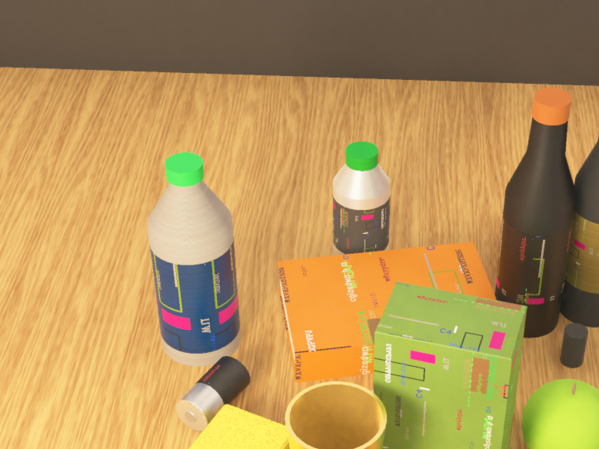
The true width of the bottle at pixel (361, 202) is 5.2 cm.
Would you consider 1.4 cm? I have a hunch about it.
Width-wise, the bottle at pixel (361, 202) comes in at 5.2 cm.
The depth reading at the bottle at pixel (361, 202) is 111.2 cm.
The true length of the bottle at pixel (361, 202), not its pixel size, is 10.6 cm.
